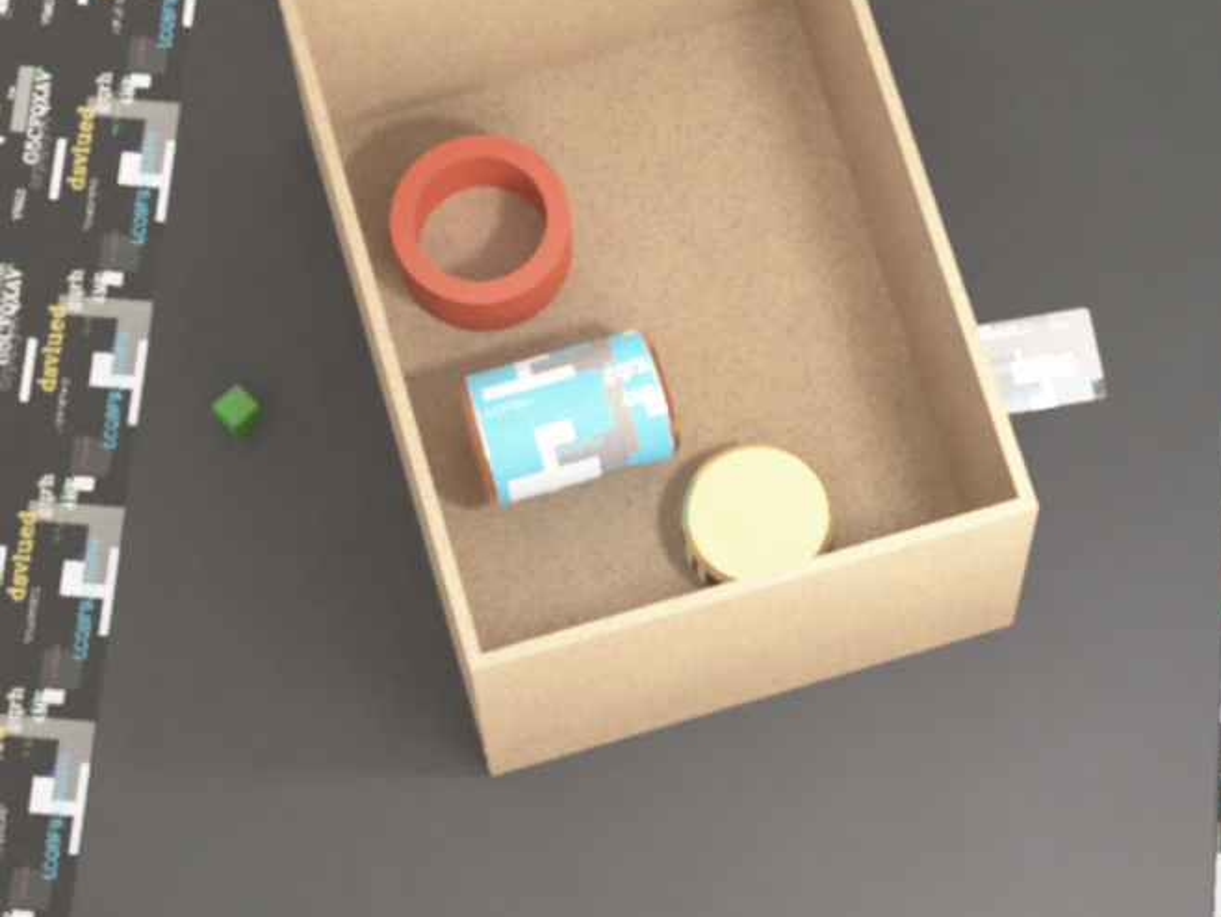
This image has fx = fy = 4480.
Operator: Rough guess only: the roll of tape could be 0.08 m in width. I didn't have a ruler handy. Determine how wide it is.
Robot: In reality, the roll of tape is 0.1 m wide.
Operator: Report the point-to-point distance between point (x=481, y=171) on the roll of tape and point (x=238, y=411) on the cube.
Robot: From point (x=481, y=171) on the roll of tape to point (x=238, y=411) on the cube it is 0.19 m.
